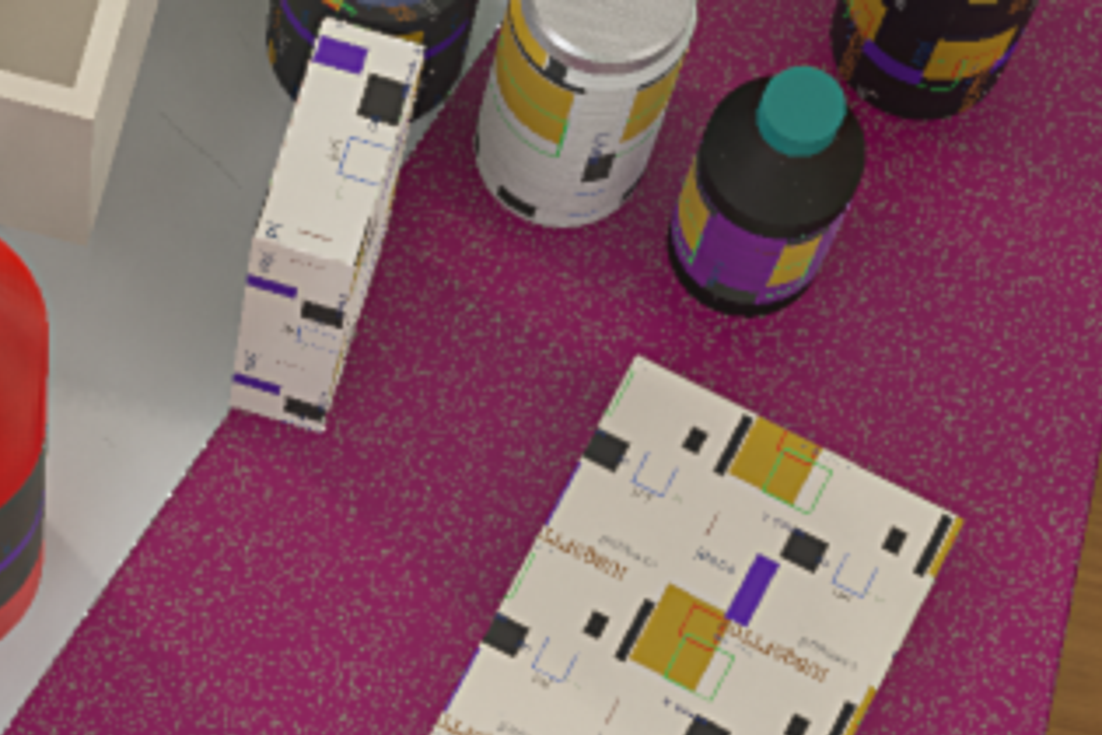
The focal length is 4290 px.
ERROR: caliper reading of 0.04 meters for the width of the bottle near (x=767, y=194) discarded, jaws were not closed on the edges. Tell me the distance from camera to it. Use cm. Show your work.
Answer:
True size ≈ 5.9 cm
Edges: (695, 163), (842, 219)
Size in the image = sqrt((842 - 695)^2 + (219 - 163)^2) = 157 px
Depth = focal length * true size / size in the image = 4290 * 5.9 / 157 = 161.2 cm
